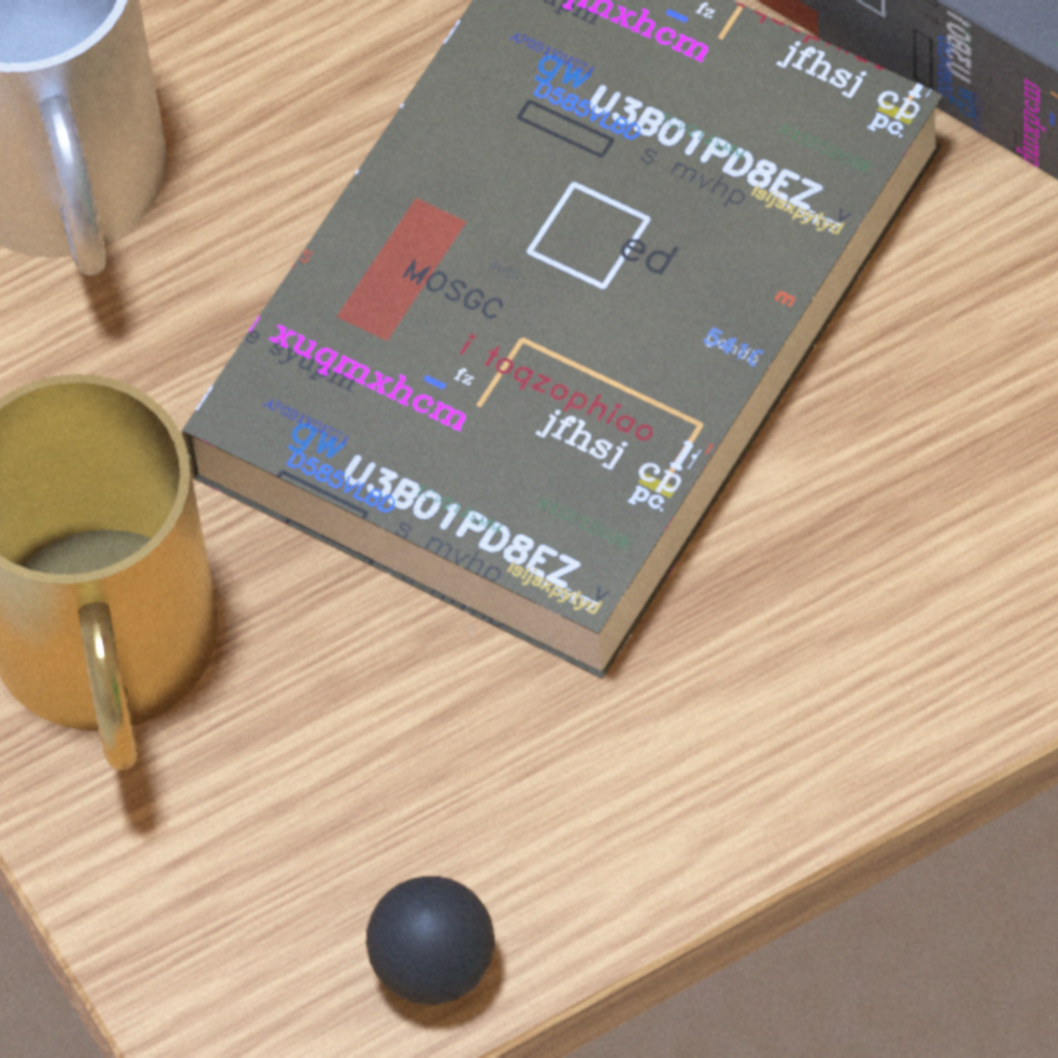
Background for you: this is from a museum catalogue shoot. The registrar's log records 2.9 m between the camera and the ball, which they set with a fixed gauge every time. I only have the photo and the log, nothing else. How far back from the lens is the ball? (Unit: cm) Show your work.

Distance from the camera ≈ 290.0 cm (from the question)
So the depth is 290.0 cm.
